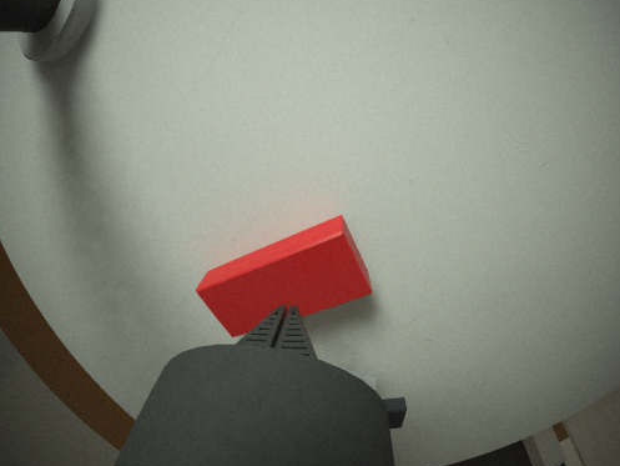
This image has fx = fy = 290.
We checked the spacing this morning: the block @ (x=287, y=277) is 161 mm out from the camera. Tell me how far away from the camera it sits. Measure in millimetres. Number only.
161
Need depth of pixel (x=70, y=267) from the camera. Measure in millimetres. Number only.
213
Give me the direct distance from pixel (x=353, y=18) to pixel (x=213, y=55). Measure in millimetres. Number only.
79
